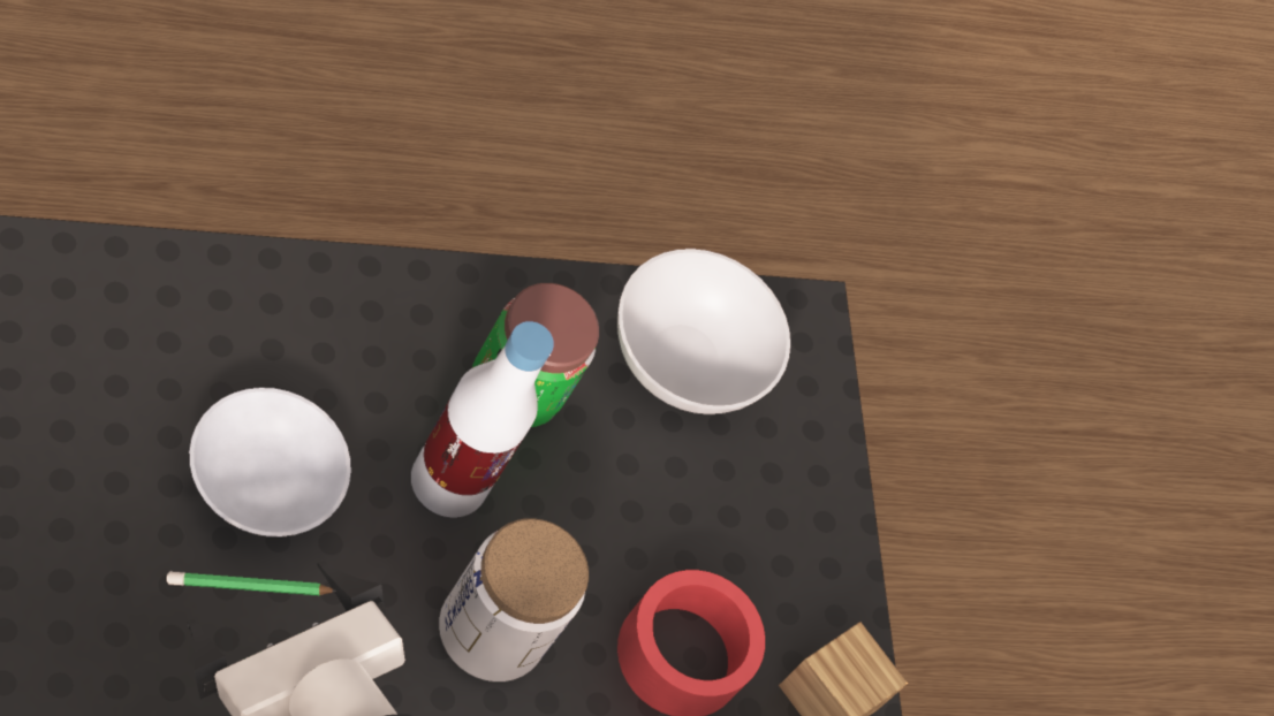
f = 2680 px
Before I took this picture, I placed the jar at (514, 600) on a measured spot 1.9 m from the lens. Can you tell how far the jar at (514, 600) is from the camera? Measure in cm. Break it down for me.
Distance ≈ 190.0 cm, as given
Answer: 190.0 cm
